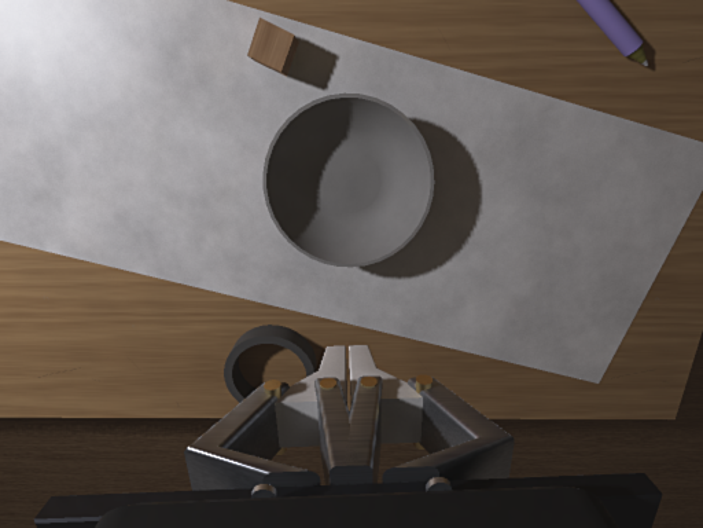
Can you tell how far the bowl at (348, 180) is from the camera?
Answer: 362 mm
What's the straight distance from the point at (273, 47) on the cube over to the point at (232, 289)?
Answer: 222 mm
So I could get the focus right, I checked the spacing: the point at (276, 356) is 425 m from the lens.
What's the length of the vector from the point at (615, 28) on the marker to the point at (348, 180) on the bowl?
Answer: 245 mm
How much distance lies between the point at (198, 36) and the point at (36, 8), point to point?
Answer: 131 mm
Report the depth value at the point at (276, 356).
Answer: Roughly 425 mm. The 425 m figure must have the wrong number or unit.
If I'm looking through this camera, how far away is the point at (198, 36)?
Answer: 329 mm
